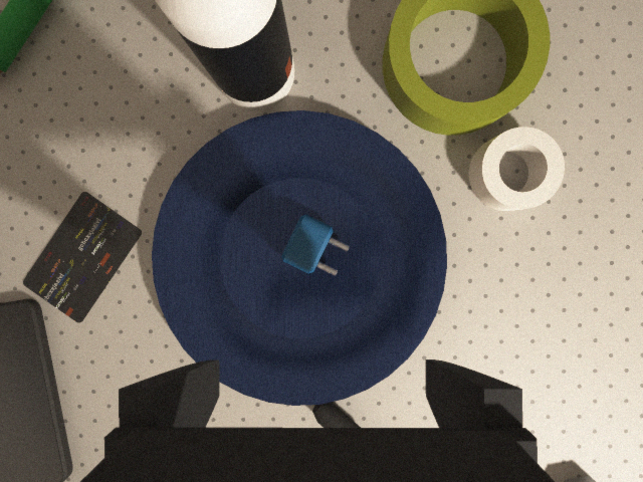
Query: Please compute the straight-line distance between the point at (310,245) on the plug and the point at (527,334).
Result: 6.9 inches.
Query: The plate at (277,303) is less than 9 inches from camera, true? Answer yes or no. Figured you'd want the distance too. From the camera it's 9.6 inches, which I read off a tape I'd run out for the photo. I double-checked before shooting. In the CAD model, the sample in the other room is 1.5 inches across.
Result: No.
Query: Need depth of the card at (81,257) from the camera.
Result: 9.8 inches.
